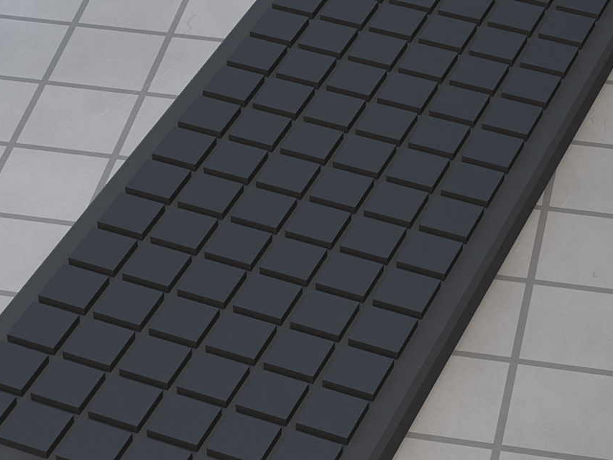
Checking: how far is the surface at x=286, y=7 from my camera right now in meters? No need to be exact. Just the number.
0.76
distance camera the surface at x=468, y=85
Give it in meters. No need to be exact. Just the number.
0.72
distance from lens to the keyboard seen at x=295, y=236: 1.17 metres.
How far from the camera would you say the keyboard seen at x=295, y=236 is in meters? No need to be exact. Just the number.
1.17
